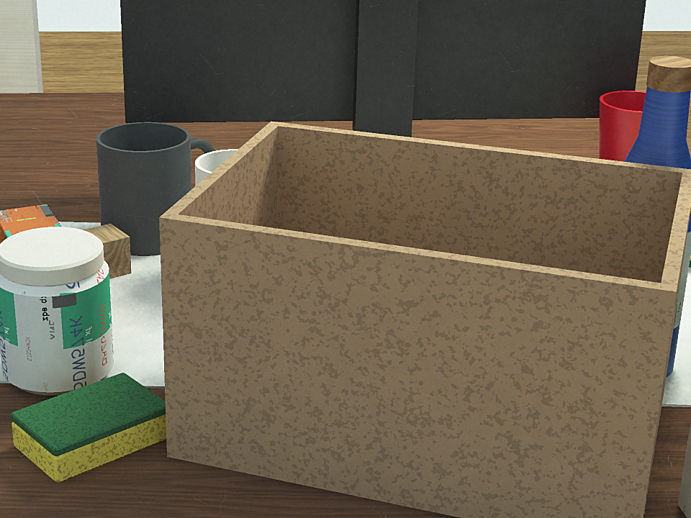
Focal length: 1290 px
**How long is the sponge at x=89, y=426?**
Along its longest axis, the sponge at x=89, y=426 measures 9.9 cm.

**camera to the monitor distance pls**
Seen from the camera, the monitor lies at a depth of 121.8 cm.

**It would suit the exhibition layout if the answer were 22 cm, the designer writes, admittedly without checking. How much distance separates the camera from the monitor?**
Relative to the camera, the monitor sits at a depth of 121.8 cm.

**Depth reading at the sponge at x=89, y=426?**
The camera sees the sponge at x=89, y=426 at a depth of 83.6 cm.

